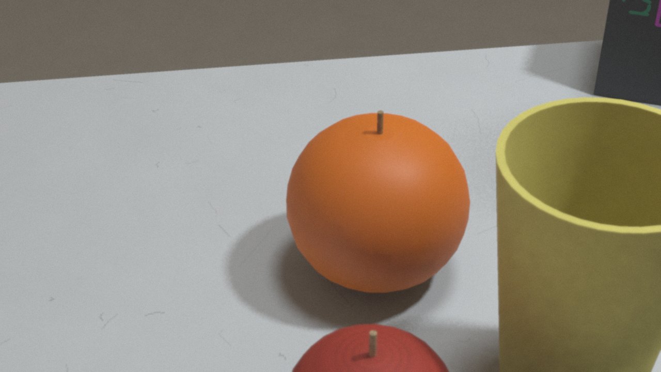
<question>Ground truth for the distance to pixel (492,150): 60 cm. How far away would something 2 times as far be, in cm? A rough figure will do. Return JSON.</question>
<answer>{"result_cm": 120}</answer>
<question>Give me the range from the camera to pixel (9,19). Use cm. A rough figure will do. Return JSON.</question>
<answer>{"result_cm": 245}</answer>
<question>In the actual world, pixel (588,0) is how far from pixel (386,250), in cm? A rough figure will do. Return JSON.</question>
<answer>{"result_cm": 219}</answer>
